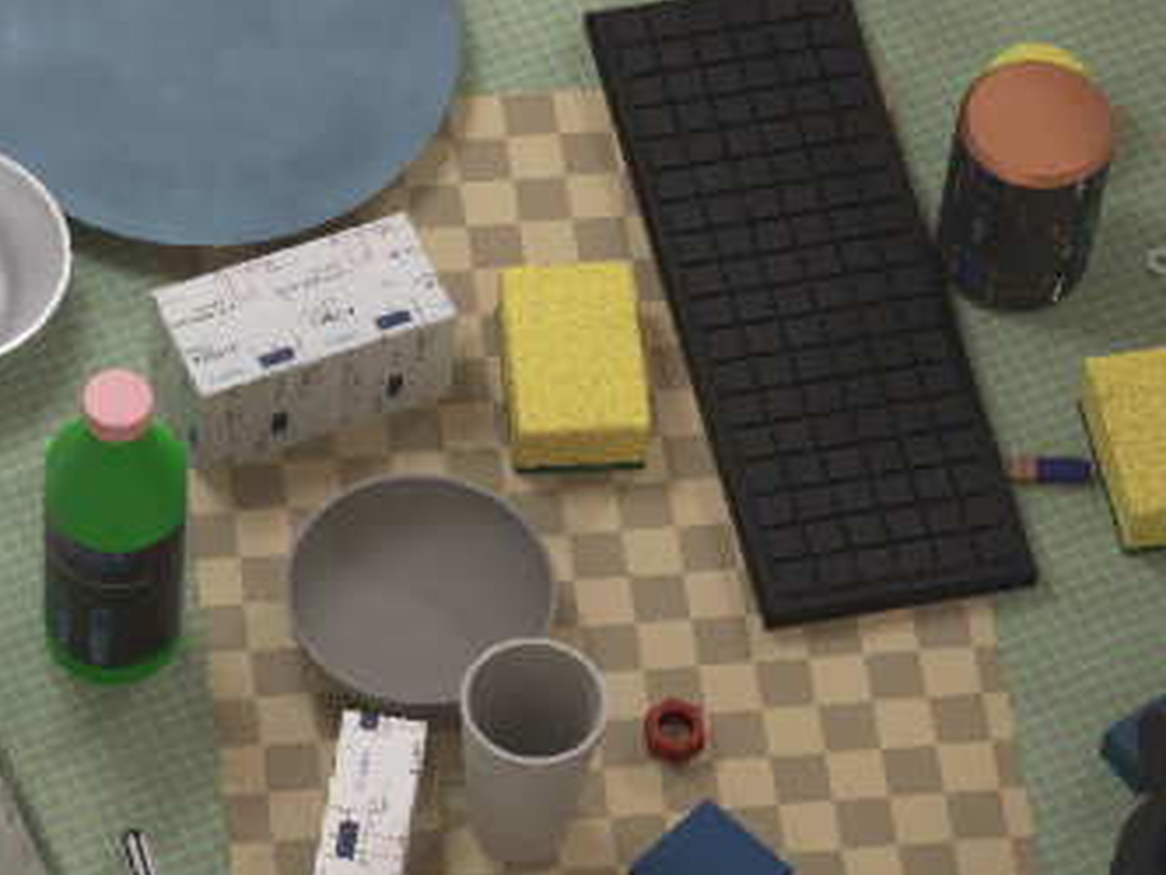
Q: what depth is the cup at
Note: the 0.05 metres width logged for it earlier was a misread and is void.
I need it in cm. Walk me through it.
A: Real size ≈ 5.7 cm
Edge pixels: (467, 754), (597, 745)
Apparent size = √((597 - 467)² + (754 - 745)²) = 130 px
Focal length ≈ 6800 px
Distance = focal length · real size / apparent size = 6800 · 5.7 / 130 = 298.2 cm
